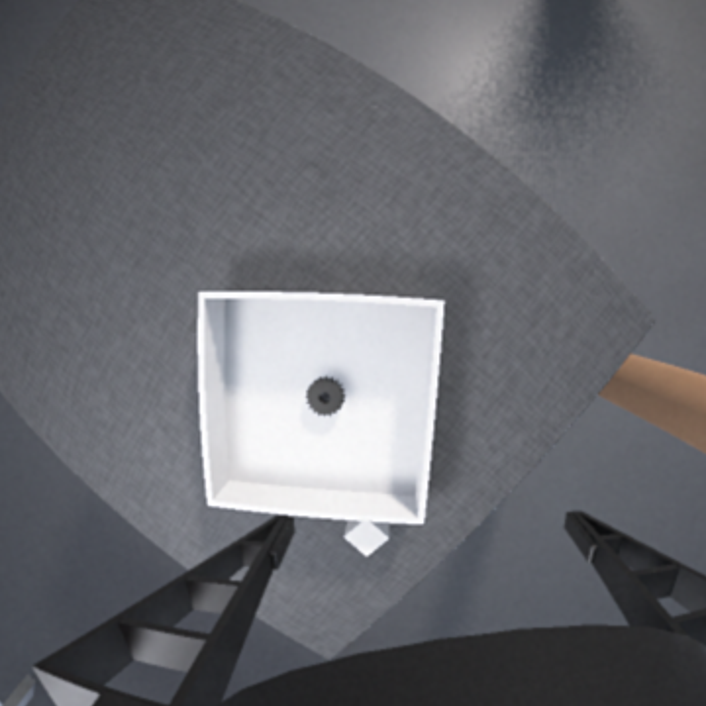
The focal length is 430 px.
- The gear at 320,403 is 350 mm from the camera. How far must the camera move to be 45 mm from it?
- 305 mm
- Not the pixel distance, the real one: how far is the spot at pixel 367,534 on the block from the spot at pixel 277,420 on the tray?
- 127 mm
